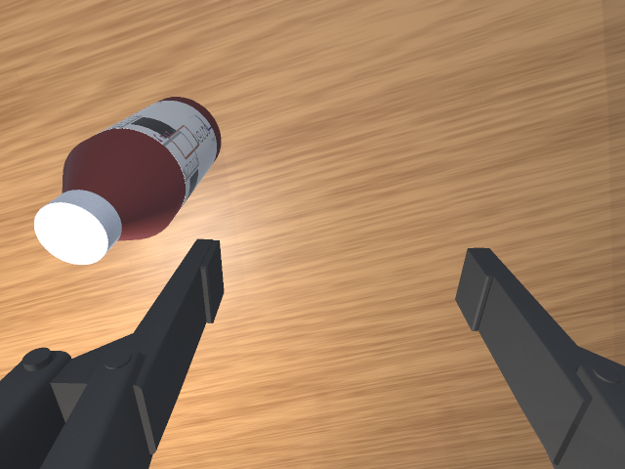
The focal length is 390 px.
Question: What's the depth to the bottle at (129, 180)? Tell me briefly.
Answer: Estimated at 18.2 centimetres.

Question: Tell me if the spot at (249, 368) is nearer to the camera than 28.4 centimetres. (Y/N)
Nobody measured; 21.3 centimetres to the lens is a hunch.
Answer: N

